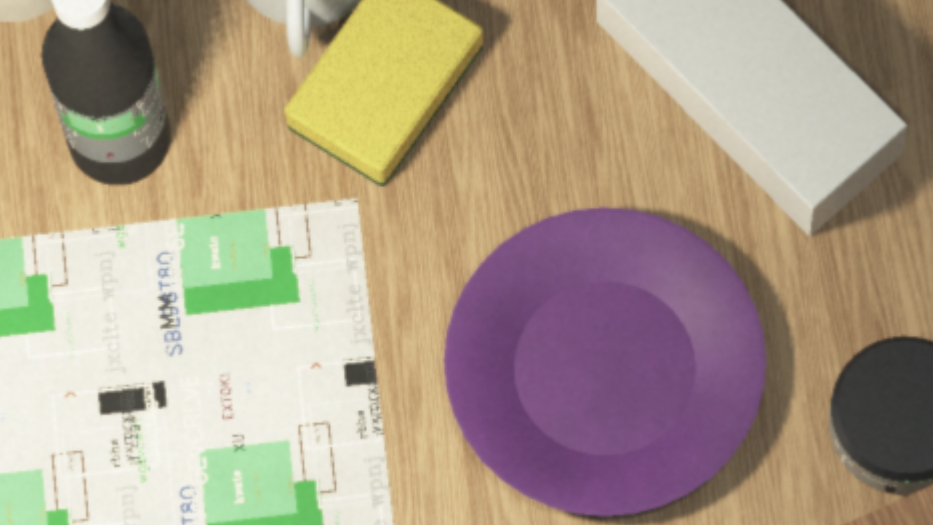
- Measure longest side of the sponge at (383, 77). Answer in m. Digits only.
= 0.11
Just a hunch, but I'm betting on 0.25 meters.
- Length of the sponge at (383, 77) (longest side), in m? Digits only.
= 0.11
